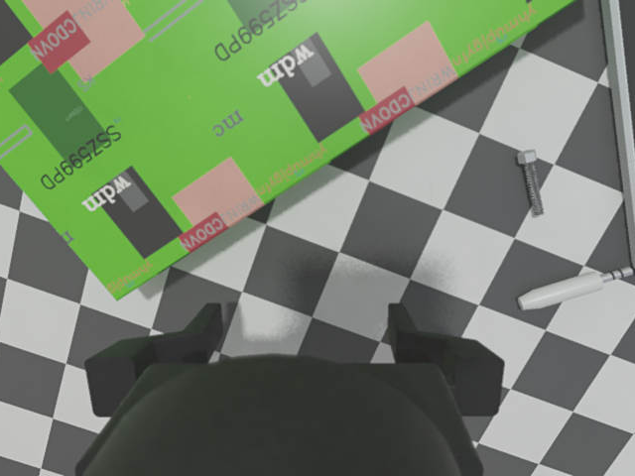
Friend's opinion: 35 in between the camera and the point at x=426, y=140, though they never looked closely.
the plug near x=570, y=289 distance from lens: 7 in
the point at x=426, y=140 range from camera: 7 in
